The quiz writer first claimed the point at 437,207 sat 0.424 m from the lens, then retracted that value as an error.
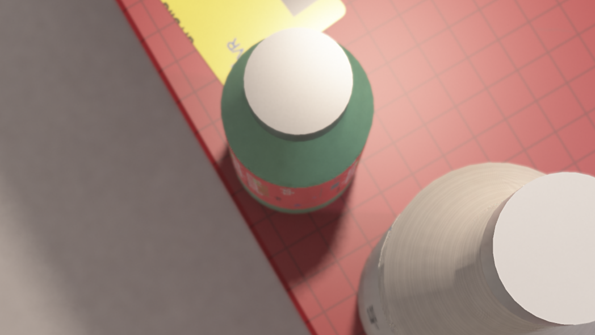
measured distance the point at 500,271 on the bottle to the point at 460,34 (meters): 0.254
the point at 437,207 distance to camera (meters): 0.346
